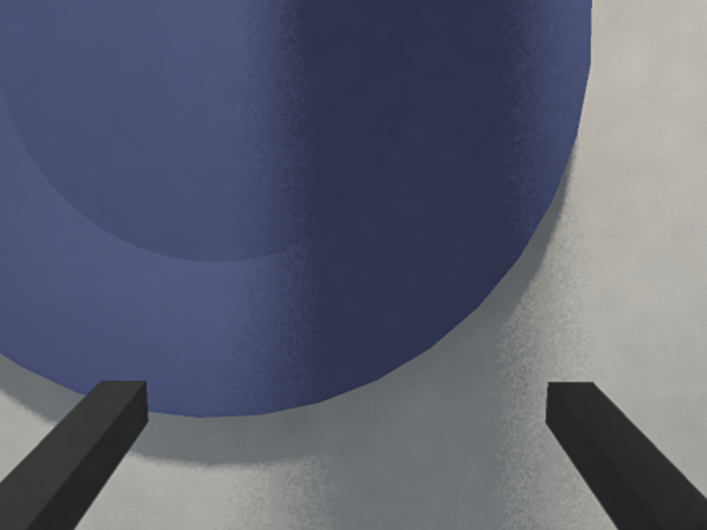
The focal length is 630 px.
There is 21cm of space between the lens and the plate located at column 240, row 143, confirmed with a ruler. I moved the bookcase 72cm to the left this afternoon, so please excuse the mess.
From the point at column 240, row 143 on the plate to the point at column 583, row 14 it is 11cm.
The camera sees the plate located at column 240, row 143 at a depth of 21cm.
